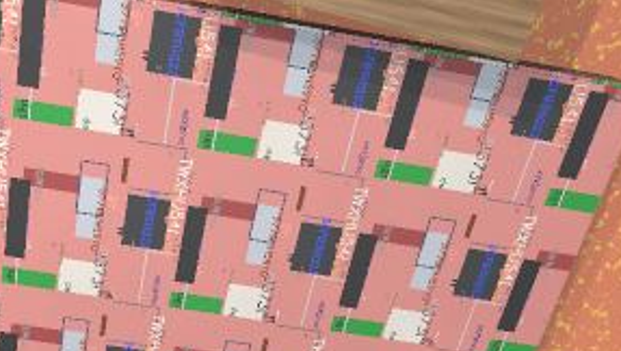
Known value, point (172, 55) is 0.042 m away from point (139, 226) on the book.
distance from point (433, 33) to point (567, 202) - 0.068 m.
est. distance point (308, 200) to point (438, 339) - 0.054 m.
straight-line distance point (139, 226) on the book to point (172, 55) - 0.042 m.
